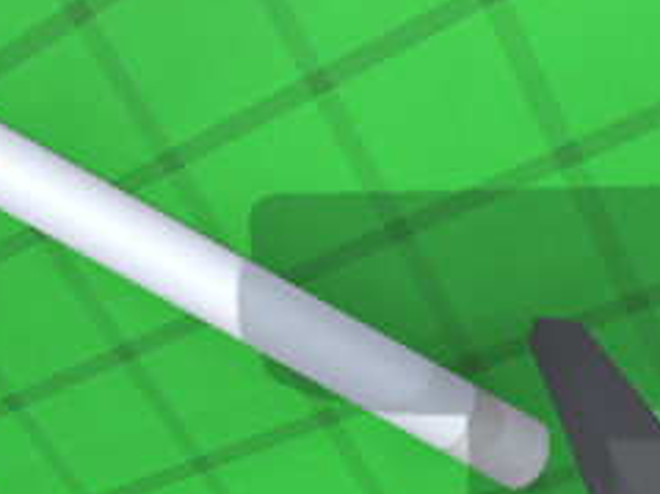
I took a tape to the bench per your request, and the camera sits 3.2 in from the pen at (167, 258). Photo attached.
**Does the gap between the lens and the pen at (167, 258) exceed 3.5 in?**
No.

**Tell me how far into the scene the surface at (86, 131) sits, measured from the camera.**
It's 3.3 in away.

